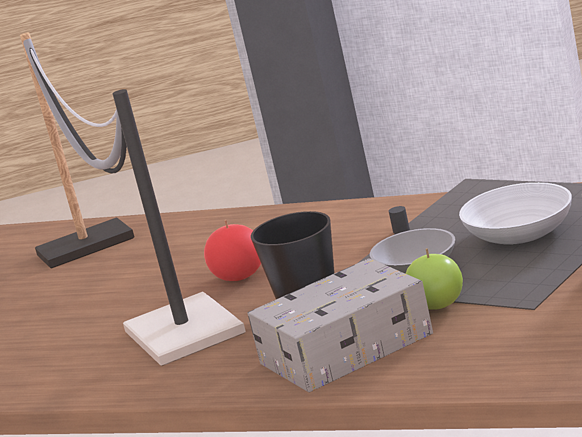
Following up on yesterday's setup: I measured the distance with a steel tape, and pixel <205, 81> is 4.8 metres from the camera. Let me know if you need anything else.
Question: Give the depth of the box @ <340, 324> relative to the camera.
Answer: 1.49 metres

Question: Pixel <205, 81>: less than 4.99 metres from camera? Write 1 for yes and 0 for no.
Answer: 1

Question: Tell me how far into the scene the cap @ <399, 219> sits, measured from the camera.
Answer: 1.78 metres

